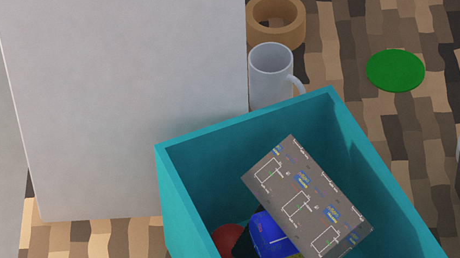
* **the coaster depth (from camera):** 2.01 metres
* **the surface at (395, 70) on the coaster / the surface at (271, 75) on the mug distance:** 0.24 metres
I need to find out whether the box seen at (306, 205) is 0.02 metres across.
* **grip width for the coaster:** 0.1 metres
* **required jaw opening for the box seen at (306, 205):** 0.09 metres
